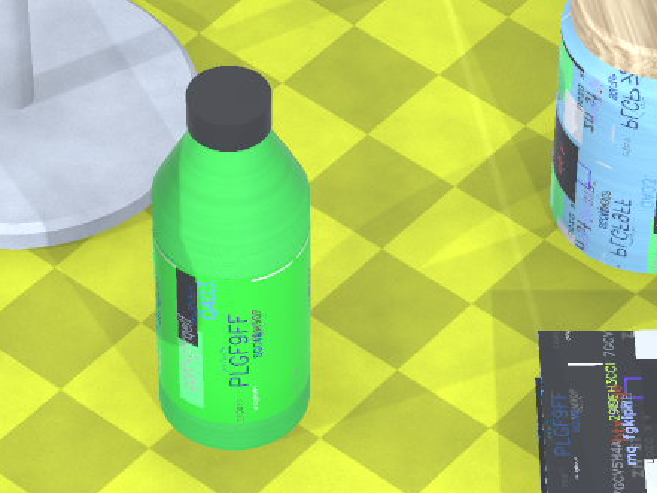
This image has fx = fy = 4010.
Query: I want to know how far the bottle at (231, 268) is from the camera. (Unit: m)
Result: 1.42 m
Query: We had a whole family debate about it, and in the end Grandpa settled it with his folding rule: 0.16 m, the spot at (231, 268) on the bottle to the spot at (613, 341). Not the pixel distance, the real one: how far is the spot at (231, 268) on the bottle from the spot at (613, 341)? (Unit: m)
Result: 0.16 m
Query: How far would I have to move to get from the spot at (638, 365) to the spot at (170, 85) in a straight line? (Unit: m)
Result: 0.24 m
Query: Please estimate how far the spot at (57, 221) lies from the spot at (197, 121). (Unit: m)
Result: 0.18 m
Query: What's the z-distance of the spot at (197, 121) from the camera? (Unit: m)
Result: 1.39 m
